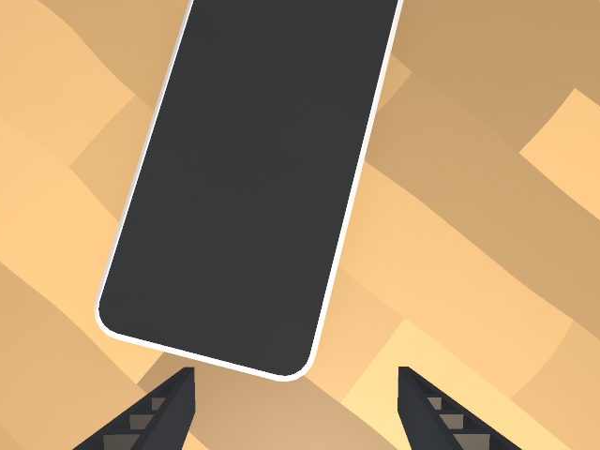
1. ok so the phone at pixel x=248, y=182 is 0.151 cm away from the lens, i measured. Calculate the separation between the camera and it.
It looks closer to 0.151 metres, so I'd double-check that 0.151 cm.
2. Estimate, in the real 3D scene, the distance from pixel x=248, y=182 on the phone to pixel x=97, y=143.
approx. 0.054 metres
